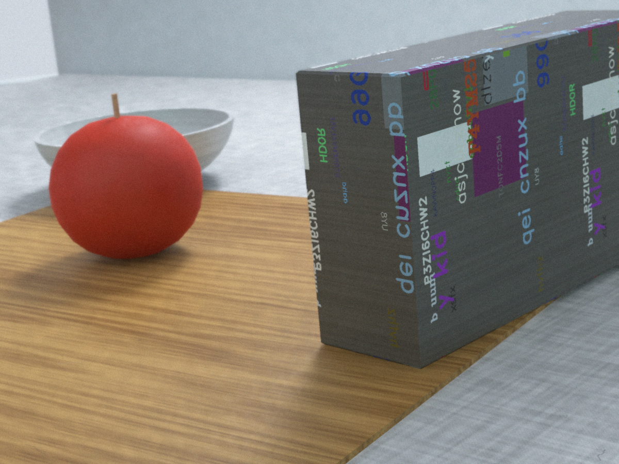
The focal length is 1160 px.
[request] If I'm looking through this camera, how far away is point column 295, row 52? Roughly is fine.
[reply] I'd estimate 100 centimeters.
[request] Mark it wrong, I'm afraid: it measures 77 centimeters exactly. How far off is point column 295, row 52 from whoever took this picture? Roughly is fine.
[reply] The camera is 77 centimeters from point column 295, row 52.
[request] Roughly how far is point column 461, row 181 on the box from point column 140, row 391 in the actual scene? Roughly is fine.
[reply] Straight line: 9 centimeters.
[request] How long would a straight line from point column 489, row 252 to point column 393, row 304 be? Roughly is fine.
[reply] Straight line: 3 centimeters.
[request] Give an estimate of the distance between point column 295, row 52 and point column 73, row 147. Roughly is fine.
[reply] Straight line: 42 centimeters.
